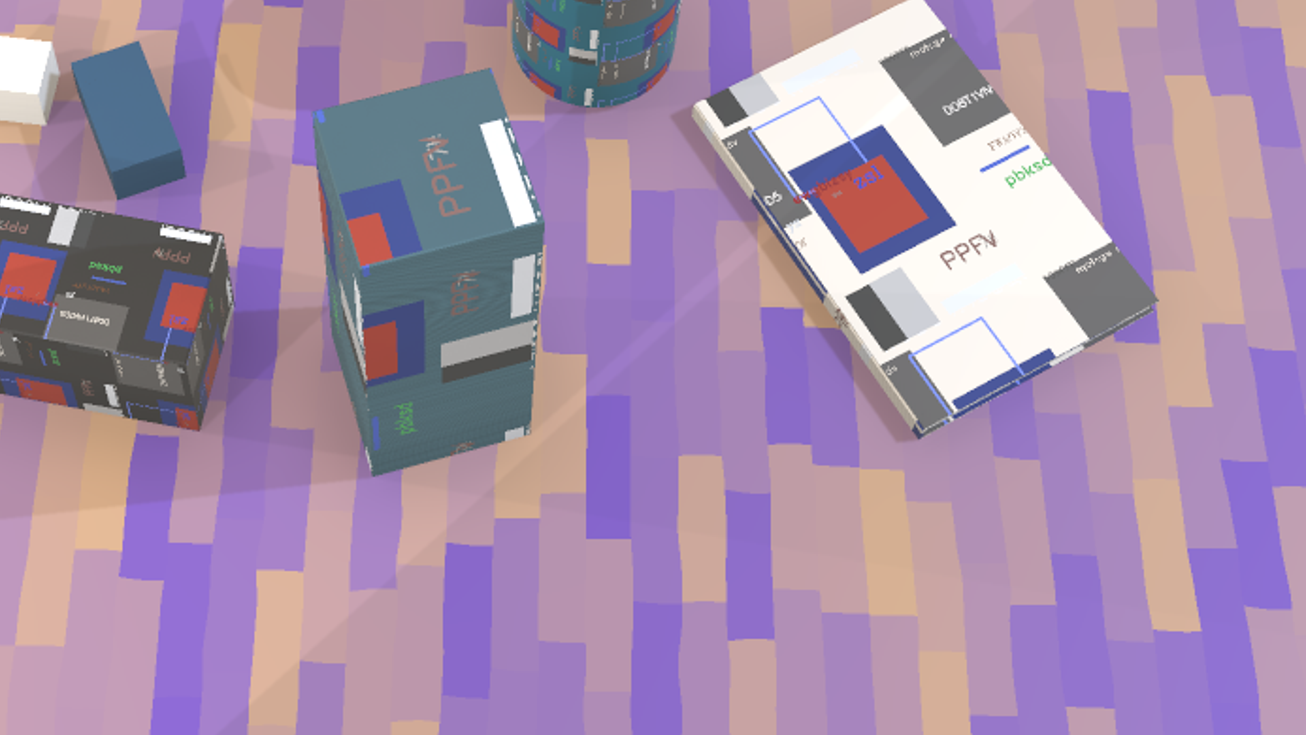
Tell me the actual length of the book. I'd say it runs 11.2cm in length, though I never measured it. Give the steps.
Distance from the camera ≈ 114.2 cm
Opposite edges: (812, 47), (1039, 371)
Size in pixels = √((1039 - 812)² + (371 - 47)²) = 396 px
Focal length ≈ 2480 px
Real size = distance from the camera · size in pixels / focal length = 114.2 · 396 / 2480 = 18.2 cm
